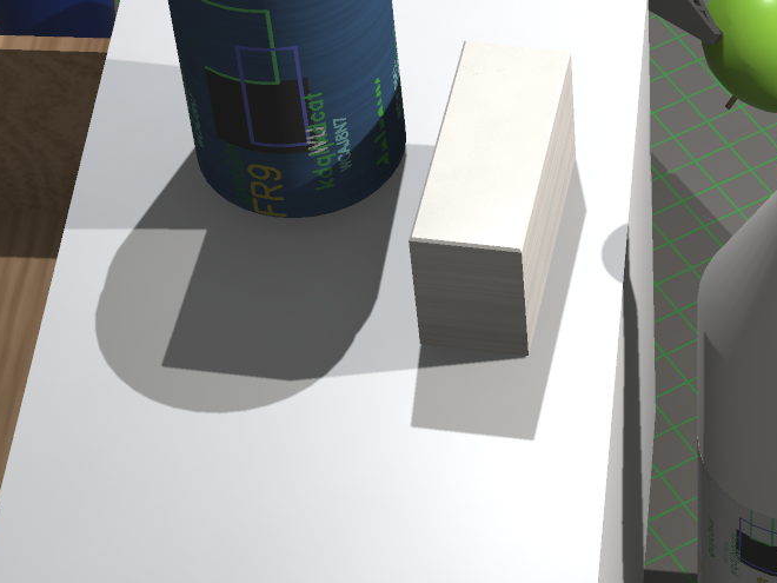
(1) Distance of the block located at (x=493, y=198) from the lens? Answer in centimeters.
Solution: around 102.5 centimetres
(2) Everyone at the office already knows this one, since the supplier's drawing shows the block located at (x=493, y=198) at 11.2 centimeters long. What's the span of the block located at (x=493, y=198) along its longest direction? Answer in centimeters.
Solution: 11.2 centimetres
